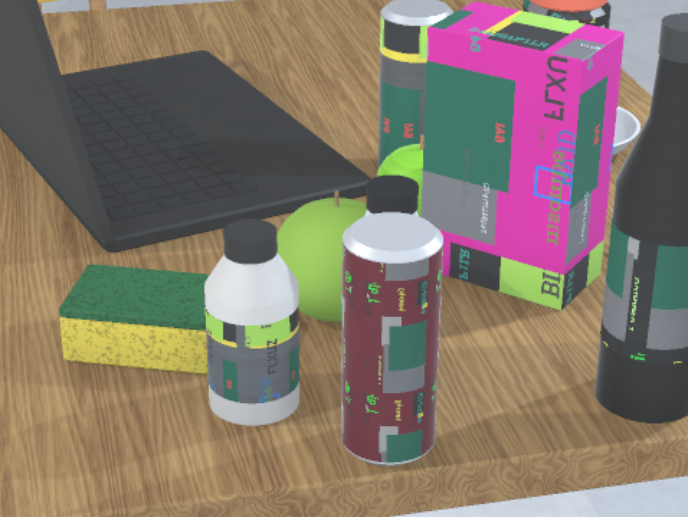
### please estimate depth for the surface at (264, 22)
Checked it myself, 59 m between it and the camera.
59 m can't be right. It looks like about 59.1 inches.

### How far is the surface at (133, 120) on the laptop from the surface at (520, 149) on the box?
I get 15.5 inches.

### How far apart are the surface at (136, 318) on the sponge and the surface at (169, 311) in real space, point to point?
My estimate is 0.8 inches.

